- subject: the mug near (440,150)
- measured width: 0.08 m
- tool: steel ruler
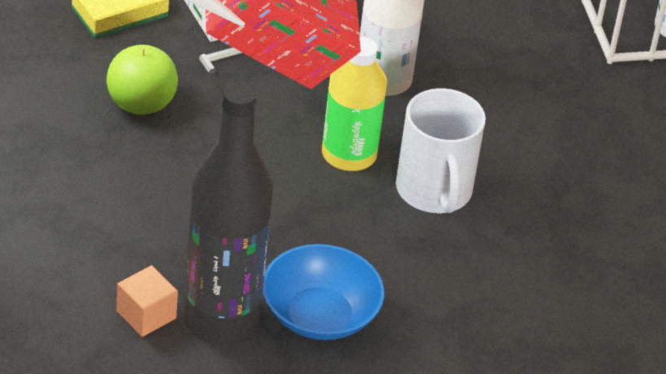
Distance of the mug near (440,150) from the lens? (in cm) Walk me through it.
Physical size = 8.0 cm (given)
Opposite edges: (401, 145), (477, 156)
Size in pixels = √((477 − 401)² + (156 − 145)²) = 77 px
Focal length ≈ 2290 px
Depth = focal length × physical size / size in pixels = 2290 × 8.0 / 77 = 237.9 cm
